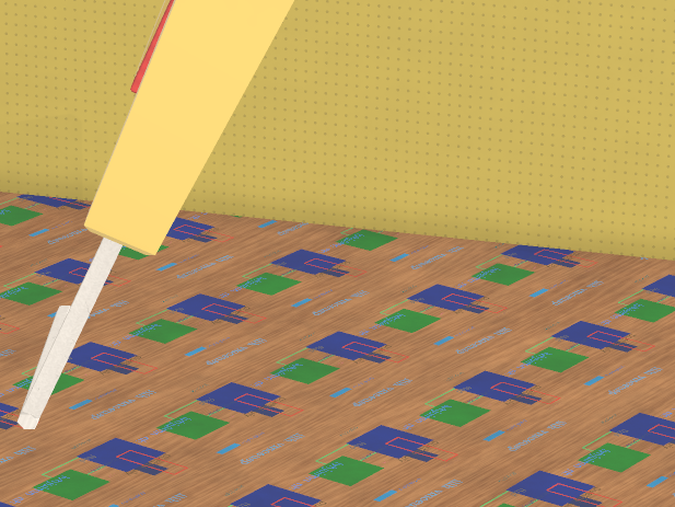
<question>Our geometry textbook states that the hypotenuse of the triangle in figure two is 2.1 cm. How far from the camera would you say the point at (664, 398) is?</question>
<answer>approx. 354.4 cm</answer>
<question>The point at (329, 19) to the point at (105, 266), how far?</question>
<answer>approx. 340.4 cm</answer>
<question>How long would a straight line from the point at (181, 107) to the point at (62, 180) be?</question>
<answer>approx. 359.5 cm</answer>
